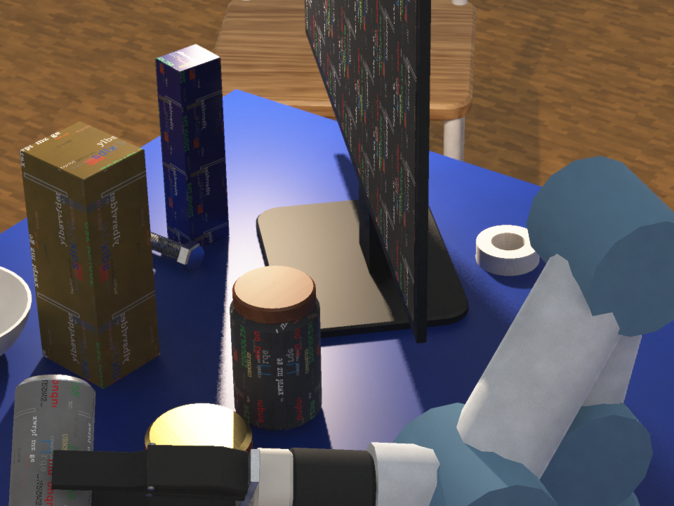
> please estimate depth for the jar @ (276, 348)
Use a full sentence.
The jar @ (276, 348) sits 153cm from the camera.
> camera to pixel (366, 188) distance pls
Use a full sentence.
The camera is separated from pixel (366, 188) by 166cm.
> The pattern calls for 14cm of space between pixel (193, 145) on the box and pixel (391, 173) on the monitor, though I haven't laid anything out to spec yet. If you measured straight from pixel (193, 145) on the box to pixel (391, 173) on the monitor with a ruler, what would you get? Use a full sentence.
The distance from pixel (193, 145) on the box to pixel (391, 173) on the monitor is 30cm.
